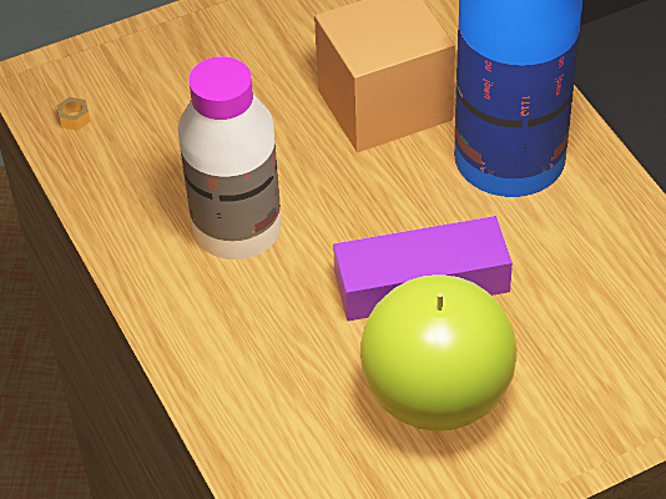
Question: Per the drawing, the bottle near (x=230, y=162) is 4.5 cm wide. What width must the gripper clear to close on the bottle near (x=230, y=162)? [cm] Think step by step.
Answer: True span = 4.5 cm (your figure)
So the width is 4.5 cm.
